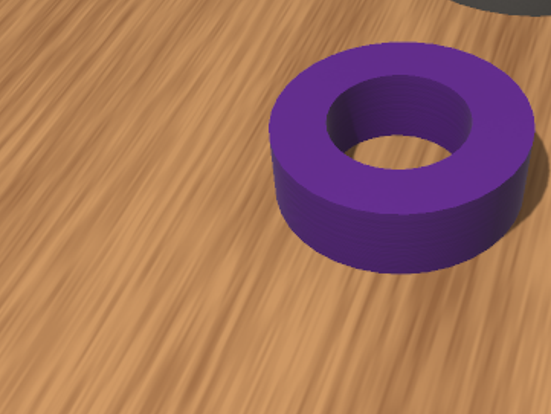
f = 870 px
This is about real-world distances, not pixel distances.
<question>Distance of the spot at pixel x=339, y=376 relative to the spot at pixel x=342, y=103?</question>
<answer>67 mm.</answer>
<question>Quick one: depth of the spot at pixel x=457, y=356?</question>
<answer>176 mm.</answer>
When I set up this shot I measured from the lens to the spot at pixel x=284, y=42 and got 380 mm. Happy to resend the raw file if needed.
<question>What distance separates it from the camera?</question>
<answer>380 mm.</answer>
